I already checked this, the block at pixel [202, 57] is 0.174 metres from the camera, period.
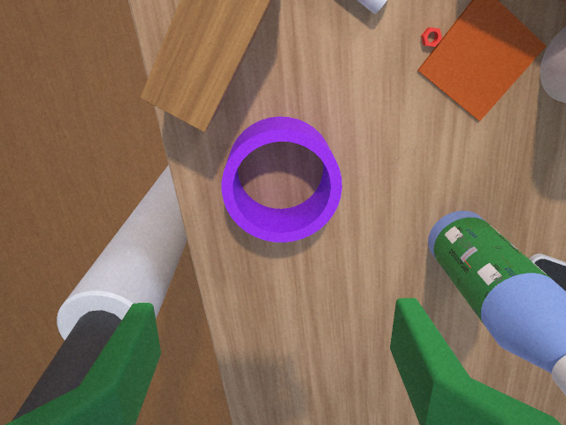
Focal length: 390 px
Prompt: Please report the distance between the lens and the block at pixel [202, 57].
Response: 0.174 metres

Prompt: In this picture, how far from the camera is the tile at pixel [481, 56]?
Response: about 0.223 metres

